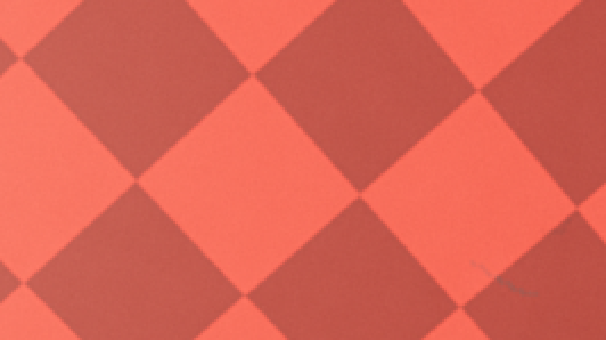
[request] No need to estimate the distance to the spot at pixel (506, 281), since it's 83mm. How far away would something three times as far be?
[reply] 249mm.
